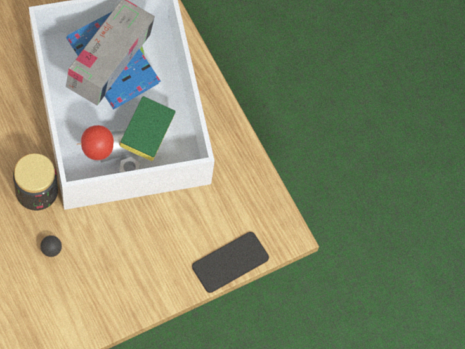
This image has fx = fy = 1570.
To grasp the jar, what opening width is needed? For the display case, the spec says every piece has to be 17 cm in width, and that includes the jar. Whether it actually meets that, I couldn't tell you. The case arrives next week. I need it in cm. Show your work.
Depth ≈ 305.2 cm
Opposite edges: (14, 185), (56, 178)
Size in pixels = √((56 − 14)² + (185 − 178)²) = 43 px
True size = depth × size in pixels ÷ focal length = 305.2 × 43 ÷ 1570 = 8.4 cm
